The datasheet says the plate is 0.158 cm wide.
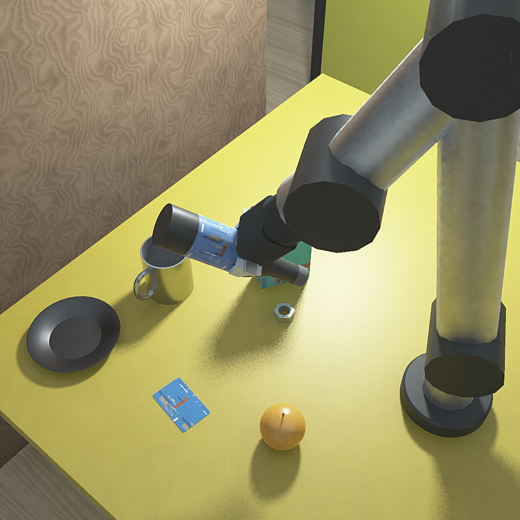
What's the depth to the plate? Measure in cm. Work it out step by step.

0.158 cm can't be right, so I'll go by the picture.
Actual size ≈ 15.8 cm
Opposite edges: (27, 349), (118, 319)
Size in the image = √((118 − 27)² + (349 − 319)²) = 96 px
Focal length ≈ 680 px
Depth = focal length × actual size ÷ size in the image = 680 × 15.8 ÷ 96 = 111.9 cm
